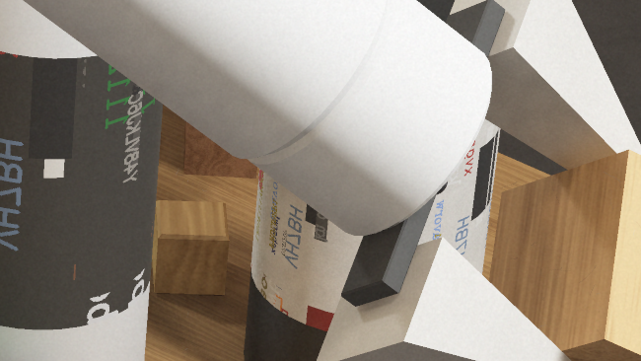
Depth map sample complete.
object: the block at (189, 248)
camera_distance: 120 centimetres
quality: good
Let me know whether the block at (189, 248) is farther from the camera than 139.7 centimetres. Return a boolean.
false
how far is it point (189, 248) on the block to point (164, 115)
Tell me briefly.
Straight line: 11.7 centimetres.
